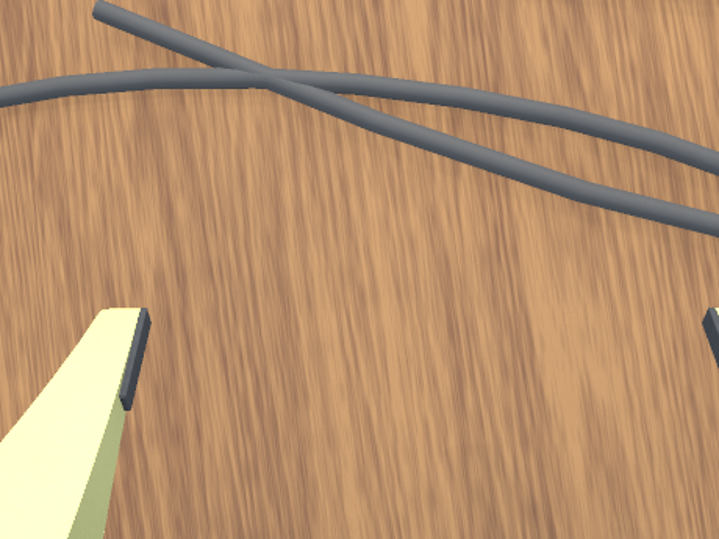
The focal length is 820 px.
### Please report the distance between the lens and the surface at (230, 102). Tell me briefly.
Roughly 20.5 centimeters from the viewpoint.

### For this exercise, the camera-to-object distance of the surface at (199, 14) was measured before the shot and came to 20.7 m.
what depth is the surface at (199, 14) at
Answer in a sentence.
20.7 m can't be right. It looks like about 20.7 centimeters.

